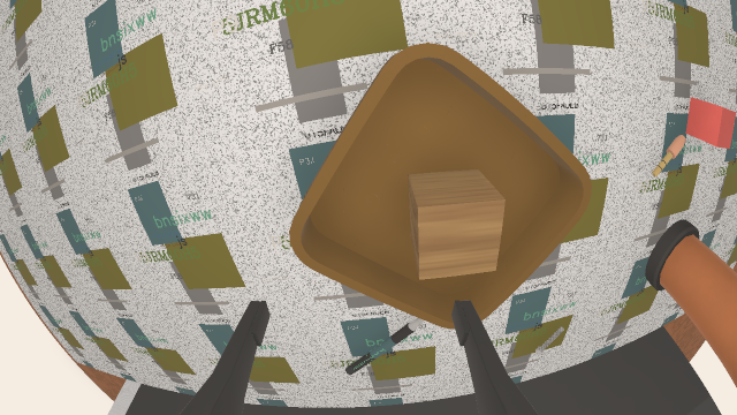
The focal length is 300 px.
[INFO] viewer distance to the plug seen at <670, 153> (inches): 7
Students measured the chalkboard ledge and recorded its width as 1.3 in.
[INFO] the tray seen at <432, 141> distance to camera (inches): 7
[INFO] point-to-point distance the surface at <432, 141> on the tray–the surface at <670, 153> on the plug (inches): 9
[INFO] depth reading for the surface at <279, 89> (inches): 7
